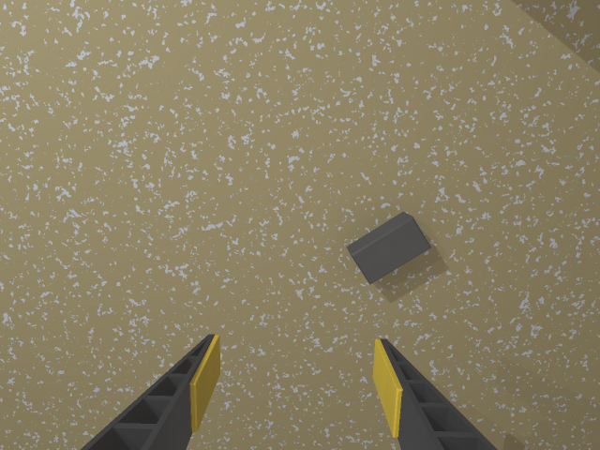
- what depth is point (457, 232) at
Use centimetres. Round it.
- 27cm, roughly.
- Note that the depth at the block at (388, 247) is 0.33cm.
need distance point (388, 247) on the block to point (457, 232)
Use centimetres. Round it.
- Roughly 7cm in a straight line.
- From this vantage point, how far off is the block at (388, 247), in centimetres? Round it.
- Roughly 25cm. The 0.33cm figure must have the wrong number or unit.
